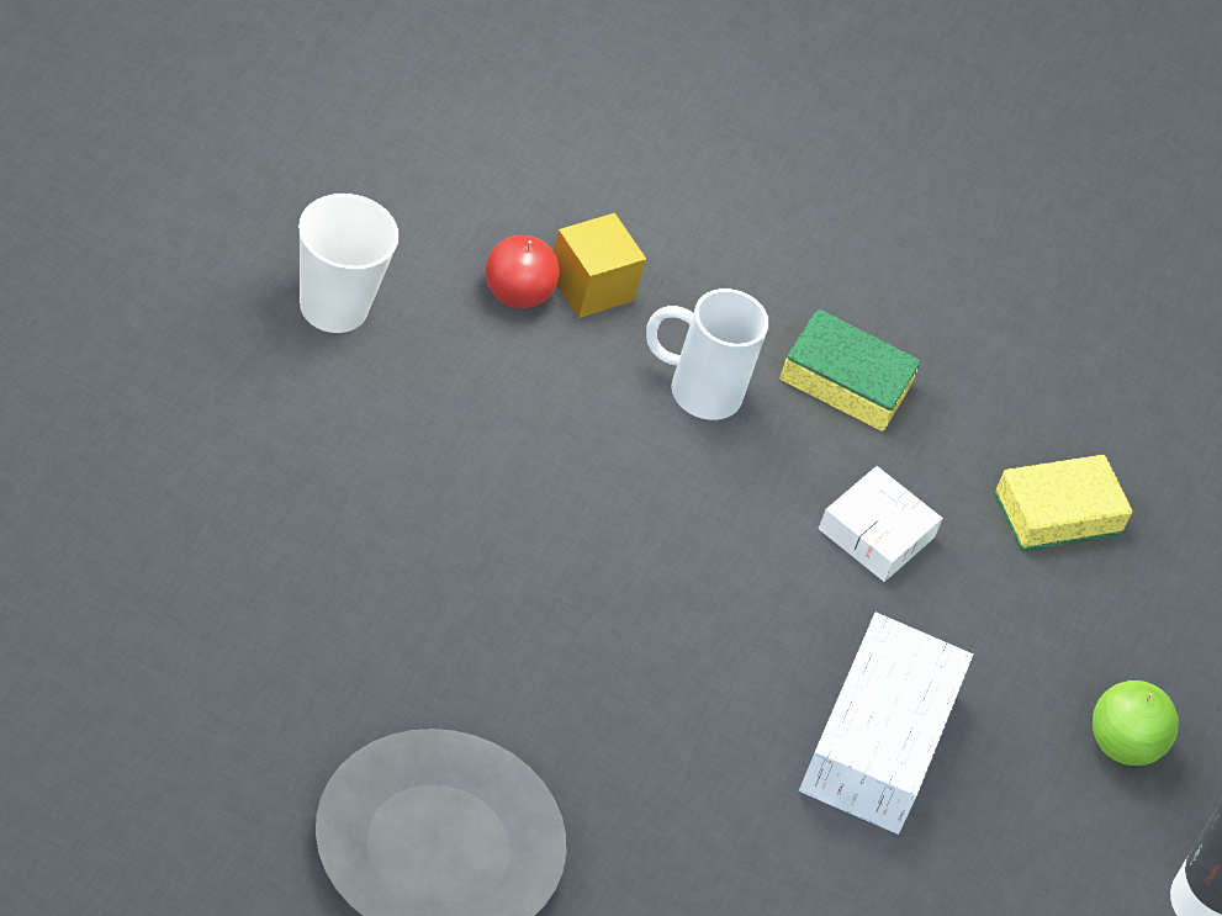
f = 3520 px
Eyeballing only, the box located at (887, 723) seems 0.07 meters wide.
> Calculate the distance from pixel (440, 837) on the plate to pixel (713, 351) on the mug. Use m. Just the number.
0.53
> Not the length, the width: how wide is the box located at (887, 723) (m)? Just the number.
0.09
